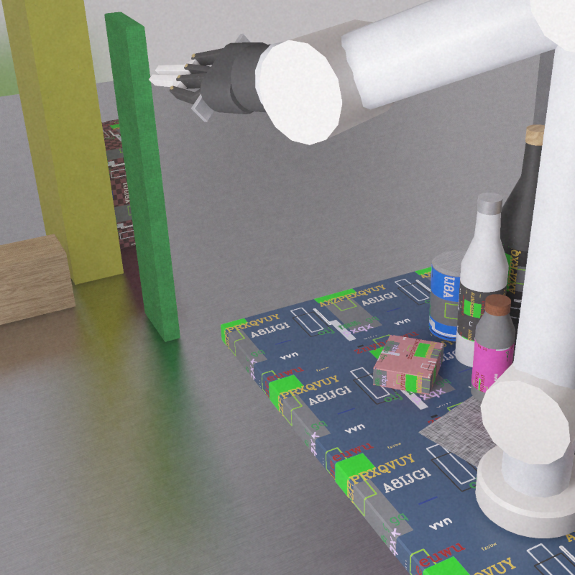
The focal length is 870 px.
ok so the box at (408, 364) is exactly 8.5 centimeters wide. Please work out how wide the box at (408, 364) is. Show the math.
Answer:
Physical size = 8.5 cm, as given
So the width is 8.5 cm.
